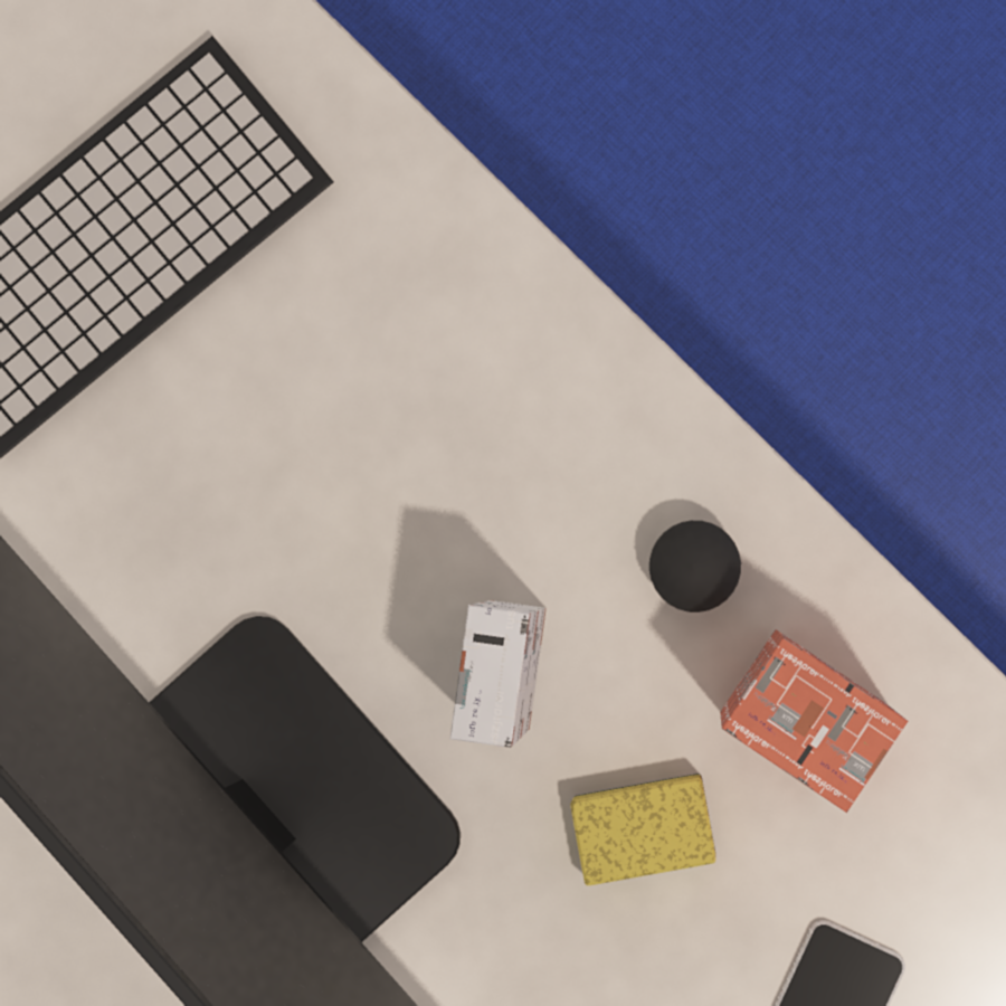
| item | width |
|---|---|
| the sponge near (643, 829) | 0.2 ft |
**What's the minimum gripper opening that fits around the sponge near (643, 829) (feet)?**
0.2 ft.

